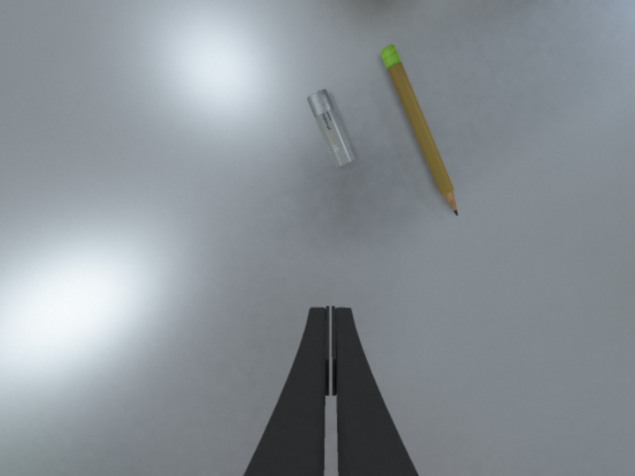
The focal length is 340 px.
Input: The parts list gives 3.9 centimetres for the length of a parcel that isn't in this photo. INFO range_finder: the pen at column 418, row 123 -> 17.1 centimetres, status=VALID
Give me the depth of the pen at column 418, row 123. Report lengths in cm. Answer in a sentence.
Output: Along the camera's viewing axis, the pen at column 418, row 123 is 17.1 centimetres out.
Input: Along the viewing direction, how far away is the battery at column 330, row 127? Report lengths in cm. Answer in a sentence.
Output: The distance between the lens and the battery at column 330, row 127 is 17.2 centimetres.
